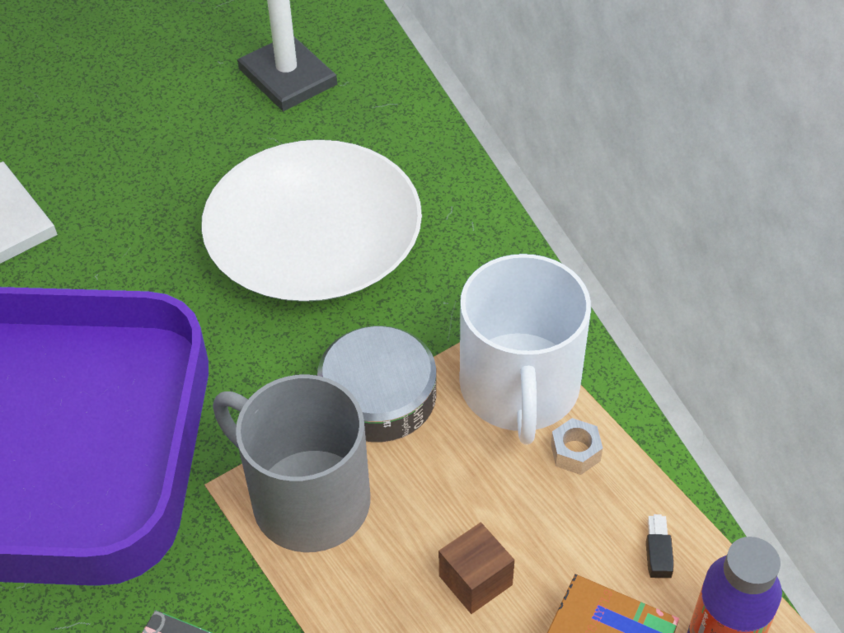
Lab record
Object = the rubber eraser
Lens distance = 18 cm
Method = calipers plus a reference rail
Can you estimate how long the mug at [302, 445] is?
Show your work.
Distance ~ 85.6 cm
Edges: (280, 378), (321, 550)
Span in the image = sqrt((321 - 280)**2 + (550 - 378)**2) = 177 px
Focal length ~ 1300 px
True span = distance * span in the image / focal length = 85.6 * 177 / 1300 = 11.7 cm
